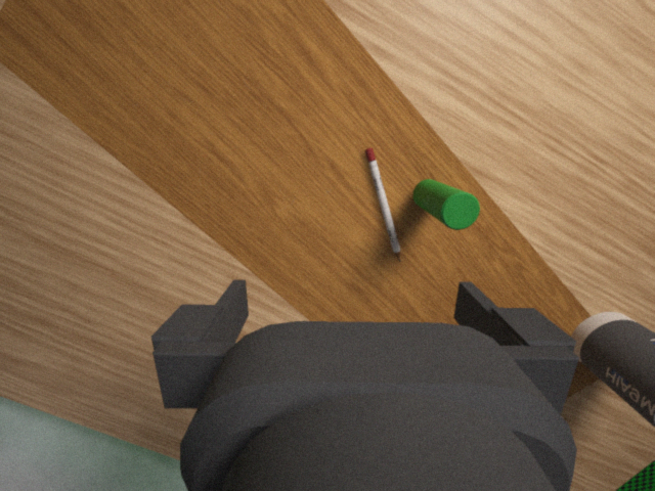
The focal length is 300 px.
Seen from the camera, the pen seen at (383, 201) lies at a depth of 0.273 m.
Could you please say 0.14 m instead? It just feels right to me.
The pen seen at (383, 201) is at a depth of 0.273 m.
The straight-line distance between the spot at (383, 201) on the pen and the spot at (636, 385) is 0.271 m.
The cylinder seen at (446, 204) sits 0.202 m from the camera.
